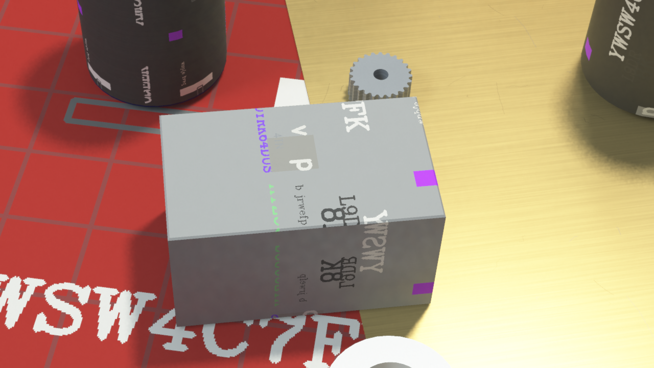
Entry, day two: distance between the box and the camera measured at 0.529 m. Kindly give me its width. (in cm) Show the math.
Distance from the camera ≈ 52.9 cm (your figure)
Edges: (167, 221), (440, 196)
Size in the image = sqrt((440 - 167)^2 + (221 - 196)^2) = 274 px
Focal length ≈ 1260 px
True size = distance from the camera * size in the image / focal length = 52.9 * 274 / 1260 = 11.5 cm
